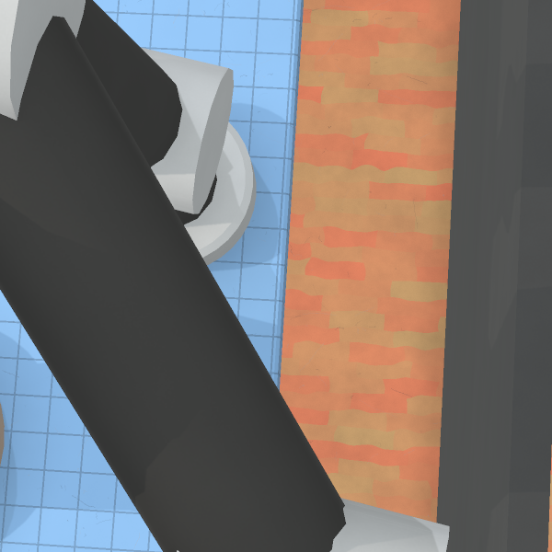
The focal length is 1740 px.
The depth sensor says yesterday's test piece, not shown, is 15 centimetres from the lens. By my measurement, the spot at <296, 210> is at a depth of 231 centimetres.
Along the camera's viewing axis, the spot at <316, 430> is 226 centimetres out.
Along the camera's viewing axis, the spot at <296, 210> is 231 centimetres out.
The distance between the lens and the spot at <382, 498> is 224 centimetres.
